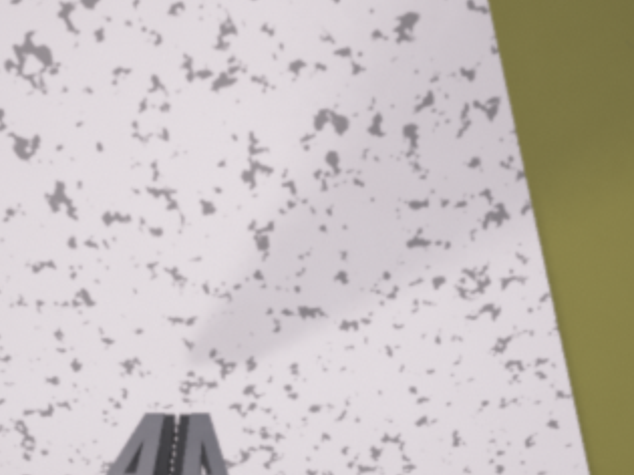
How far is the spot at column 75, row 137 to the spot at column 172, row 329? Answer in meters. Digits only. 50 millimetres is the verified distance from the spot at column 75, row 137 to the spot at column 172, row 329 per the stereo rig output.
0.05

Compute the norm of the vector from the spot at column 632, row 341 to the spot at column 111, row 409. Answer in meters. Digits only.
0.13

